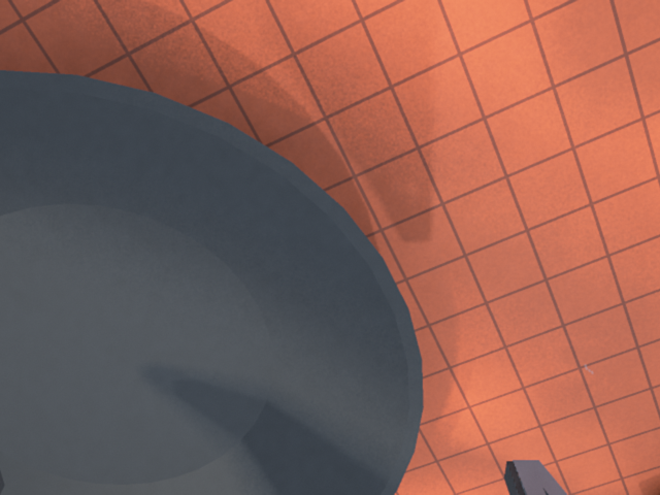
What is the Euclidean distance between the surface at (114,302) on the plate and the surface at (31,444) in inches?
2 inches
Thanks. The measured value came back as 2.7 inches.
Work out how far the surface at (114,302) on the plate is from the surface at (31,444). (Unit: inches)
2.7 inches
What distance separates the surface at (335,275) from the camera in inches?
7.3 inches
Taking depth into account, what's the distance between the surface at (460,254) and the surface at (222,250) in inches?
2.8 inches
